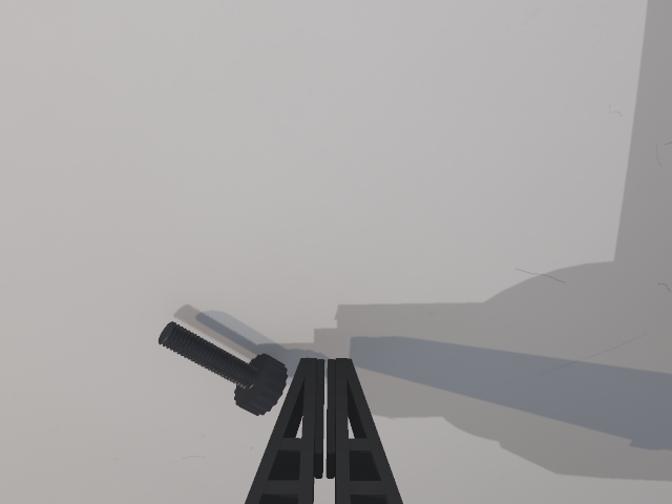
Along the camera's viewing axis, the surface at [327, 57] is 8.5 cm out.
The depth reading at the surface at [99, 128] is 9.1 cm.
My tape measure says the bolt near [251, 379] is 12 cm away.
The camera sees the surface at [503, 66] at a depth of 8.6 cm.
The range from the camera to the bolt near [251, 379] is 12 cm.
